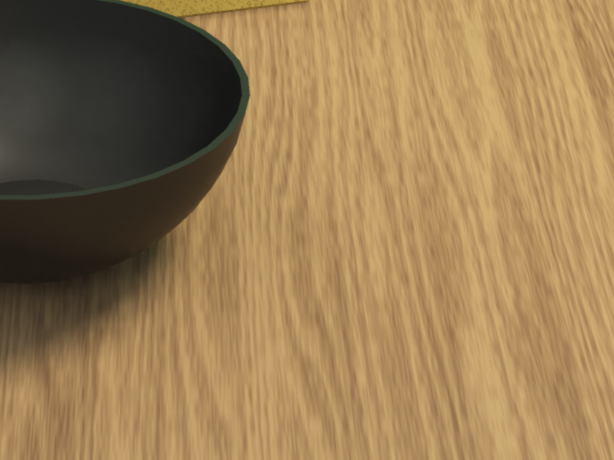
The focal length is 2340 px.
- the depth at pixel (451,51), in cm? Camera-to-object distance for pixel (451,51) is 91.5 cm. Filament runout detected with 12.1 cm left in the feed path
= 91.5
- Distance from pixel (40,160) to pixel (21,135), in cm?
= 1.2
